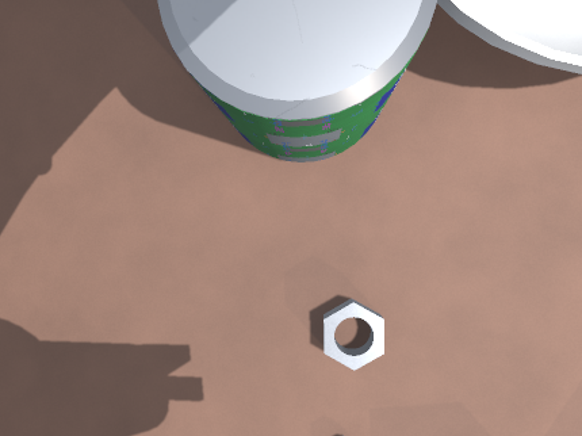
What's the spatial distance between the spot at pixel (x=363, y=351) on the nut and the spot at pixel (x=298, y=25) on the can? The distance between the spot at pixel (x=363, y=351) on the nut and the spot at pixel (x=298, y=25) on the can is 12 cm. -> The vector from the spot at pixel (x=363, y=351) on the nut to the spot at pixel (x=298, y=25) on the can has a length of 12 cm.
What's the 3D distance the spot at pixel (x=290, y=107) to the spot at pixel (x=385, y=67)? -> The straight-line distance between the spot at pixel (x=290, y=107) and the spot at pixel (x=385, y=67) is 2 cm.
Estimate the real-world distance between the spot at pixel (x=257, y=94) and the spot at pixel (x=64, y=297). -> The distance from the spot at pixel (x=257, y=94) to the spot at pixel (x=64, y=297) is 13 cm.
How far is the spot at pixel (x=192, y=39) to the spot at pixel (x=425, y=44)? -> In the real scene, the spot at pixel (x=192, y=39) and the spot at pixel (x=425, y=44) are separated by 11 cm, point to point.
